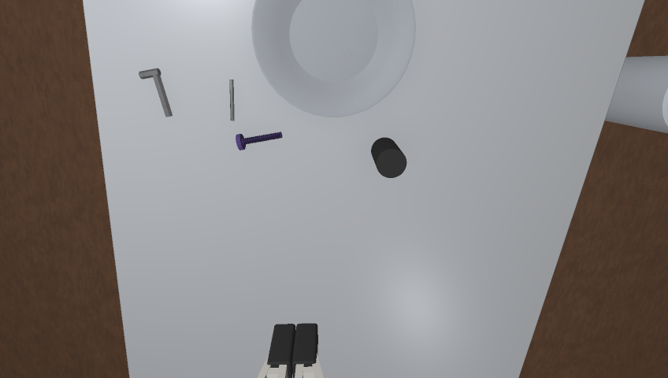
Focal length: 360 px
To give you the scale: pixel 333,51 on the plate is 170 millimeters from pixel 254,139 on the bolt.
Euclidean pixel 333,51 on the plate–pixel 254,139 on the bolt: 170 millimeters
